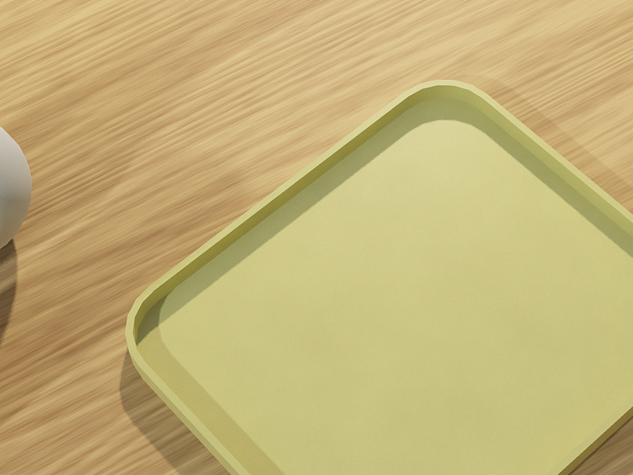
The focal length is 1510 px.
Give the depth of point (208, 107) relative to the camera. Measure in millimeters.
759 mm
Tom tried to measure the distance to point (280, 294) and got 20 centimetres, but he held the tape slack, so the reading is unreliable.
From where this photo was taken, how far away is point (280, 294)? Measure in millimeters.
699 mm
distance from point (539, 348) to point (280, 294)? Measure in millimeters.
121 mm
